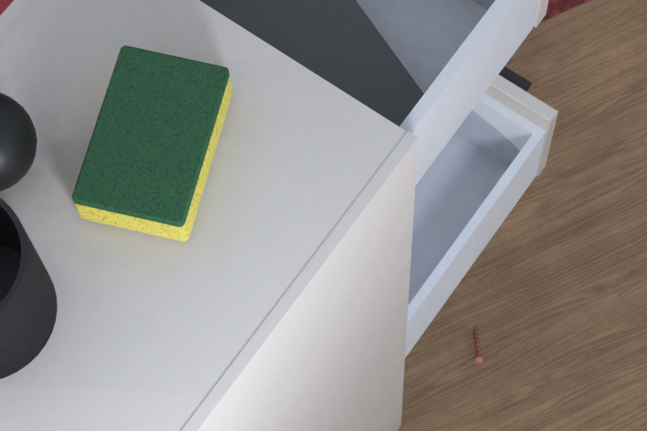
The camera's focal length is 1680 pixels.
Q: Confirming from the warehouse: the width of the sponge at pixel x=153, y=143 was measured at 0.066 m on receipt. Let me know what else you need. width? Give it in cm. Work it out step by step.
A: Real size ≈ 6.6 cm, as given
There's nothing to calculate: the width is 6.6 cm.
